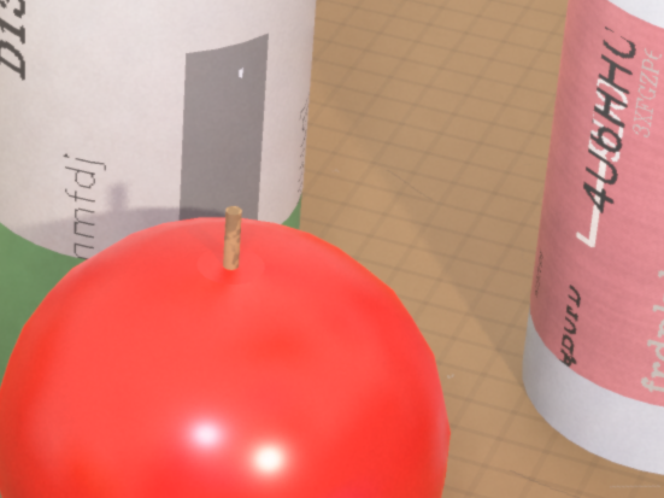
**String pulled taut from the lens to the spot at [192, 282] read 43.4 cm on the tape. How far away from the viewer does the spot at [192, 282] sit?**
43.4 cm.

